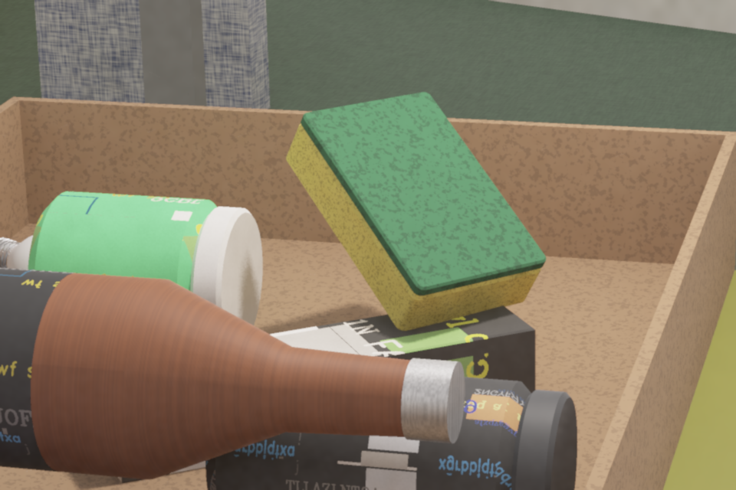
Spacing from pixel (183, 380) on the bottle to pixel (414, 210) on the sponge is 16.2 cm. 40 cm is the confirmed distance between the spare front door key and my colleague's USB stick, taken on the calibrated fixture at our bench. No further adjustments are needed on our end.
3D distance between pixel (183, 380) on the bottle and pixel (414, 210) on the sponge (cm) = 16.2
